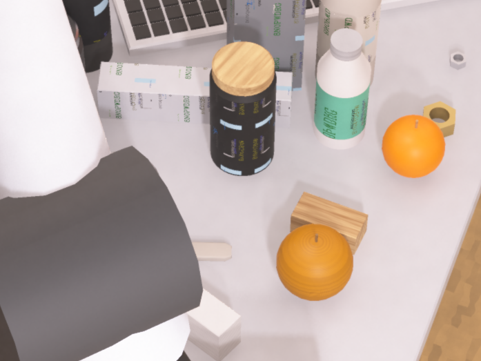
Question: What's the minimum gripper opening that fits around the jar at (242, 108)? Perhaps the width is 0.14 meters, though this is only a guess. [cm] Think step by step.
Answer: Distance from the camera ≈ 157.3 cm
Edges: (210, 108), (275, 108)
Span in the image = 275 − 210 = 65 px
Focal length ≈ 1690 px
True span = distance from the camera × span in the image ÷ focal length = 157.3 × 65 ÷ 1690 = 6.0 cm
